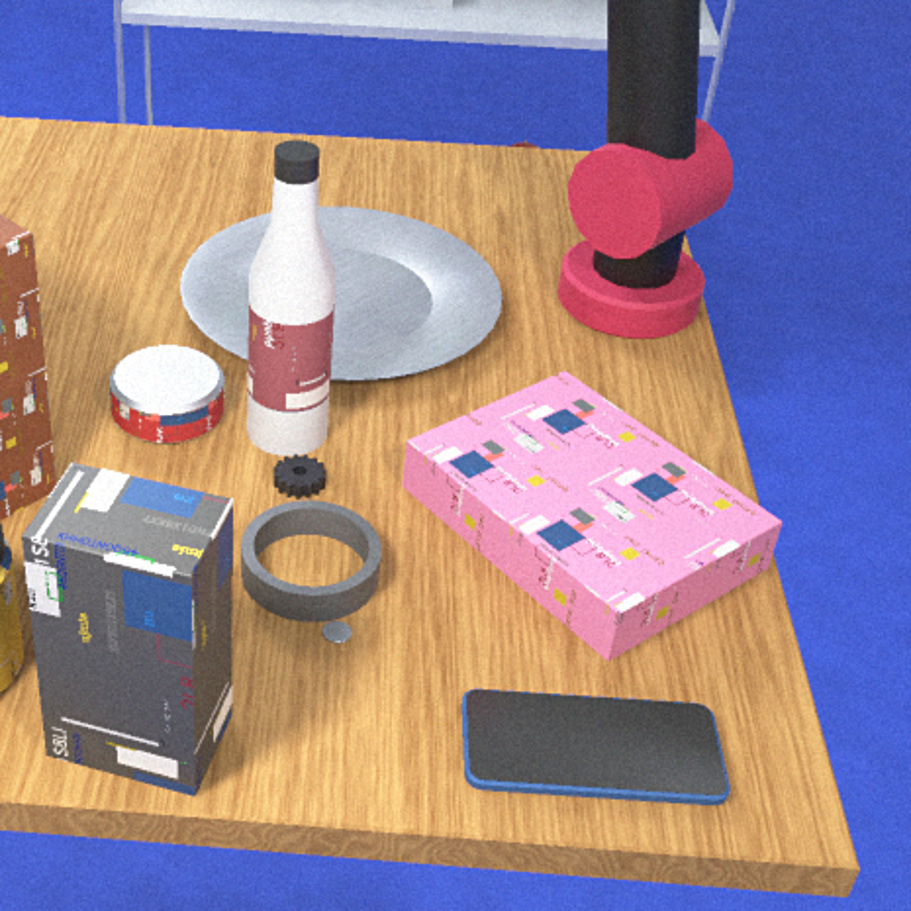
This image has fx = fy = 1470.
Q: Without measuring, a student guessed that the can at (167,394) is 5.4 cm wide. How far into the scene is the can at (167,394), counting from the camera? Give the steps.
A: Real size ≈ 8.2 cm
Opposite edges: (110, 395), (222, 395)
Apparent size = 222 - 110 = 112 px
Depth = focal length · real size / apparent size = 1470 · 8.2 / 112 = 107.6 cm
